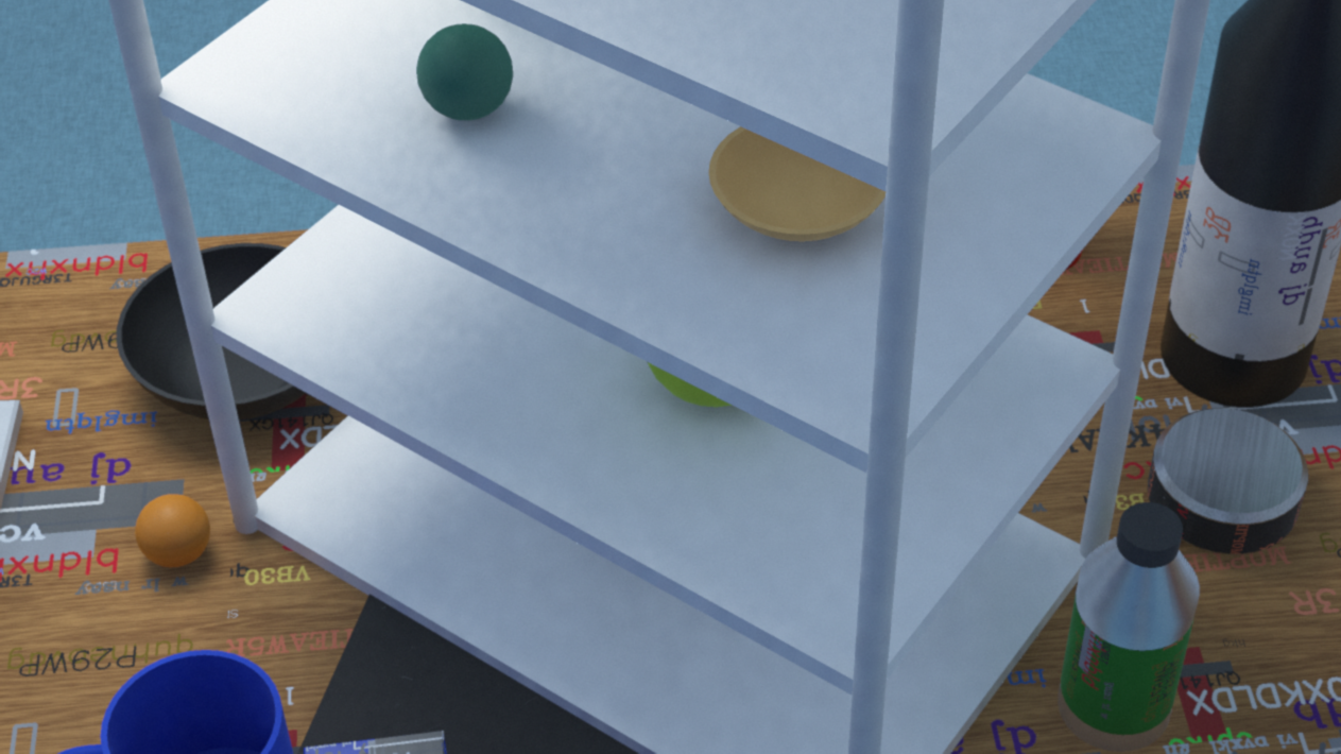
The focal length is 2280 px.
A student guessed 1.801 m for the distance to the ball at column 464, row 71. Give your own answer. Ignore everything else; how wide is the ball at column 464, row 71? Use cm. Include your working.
Depth: about 101.1 cm
Endpoints: (430, 37), (498, 106)
Apparent size = sqrt((498 - 430)^2 + (106 - 37)^2) = 97 px
Physical size = depth * apparent size / focal length = 101.1 * 97 / 2280 = 4.3 cm
